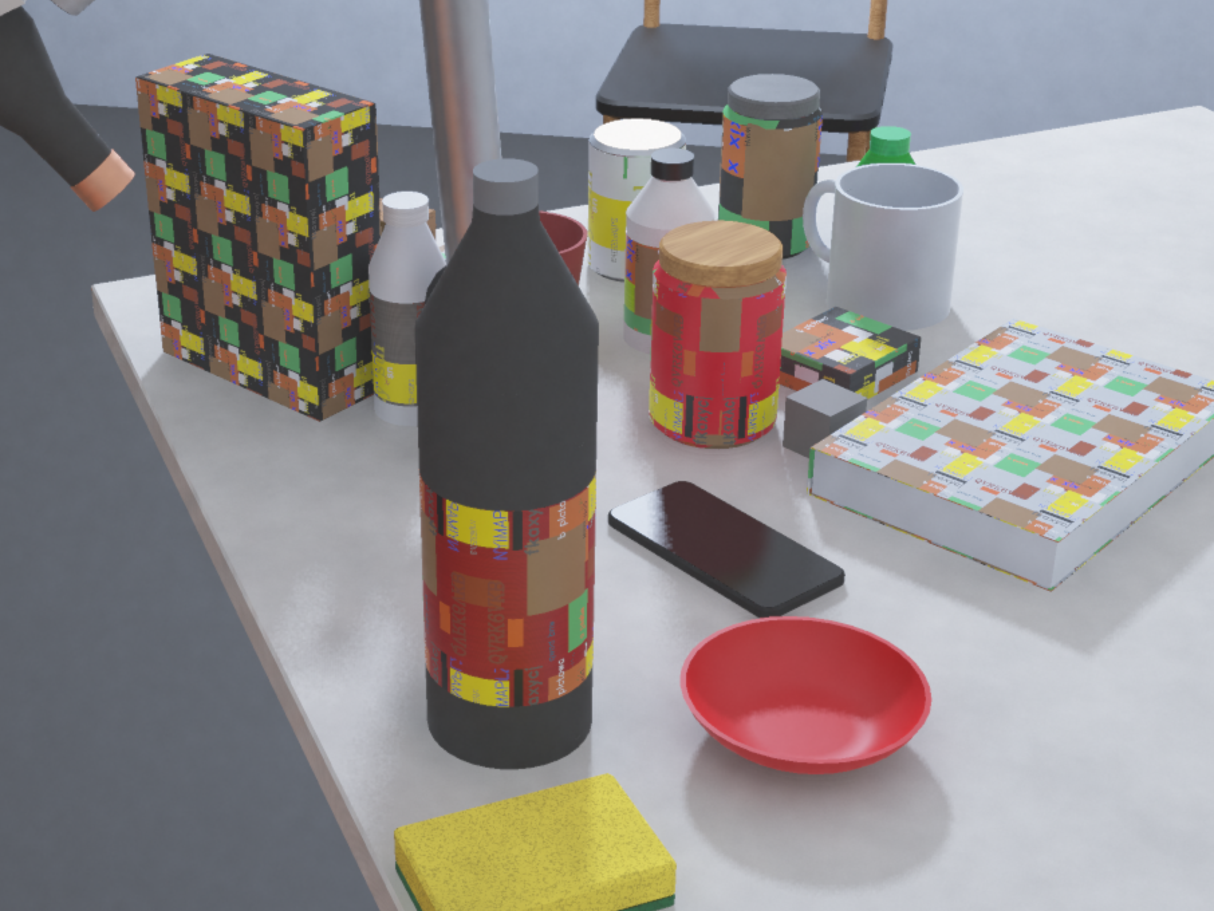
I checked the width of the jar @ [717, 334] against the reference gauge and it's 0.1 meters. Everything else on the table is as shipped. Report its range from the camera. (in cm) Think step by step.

Actual size = 10.0 cm (your figure)
Opposite edges: (651, 332), (781, 336)
Size in the image = sqrt((781 - 651)^2 + (336 - 332)^2) = 130 px
Focal length: about 1980 px
Depth = focal length * actual size / size in the image = 1980 * 10.0 / 130 = 152.3 cm
